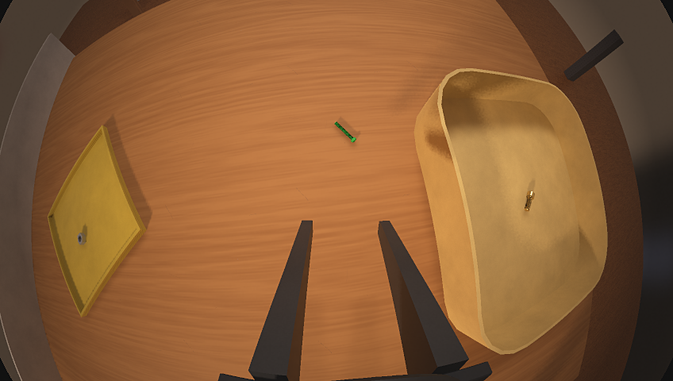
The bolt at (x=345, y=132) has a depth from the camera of 9.8in.
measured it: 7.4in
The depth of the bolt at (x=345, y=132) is 7.4in.
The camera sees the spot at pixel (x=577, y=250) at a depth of 7.2in.
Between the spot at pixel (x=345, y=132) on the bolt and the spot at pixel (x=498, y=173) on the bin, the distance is 6.1in.
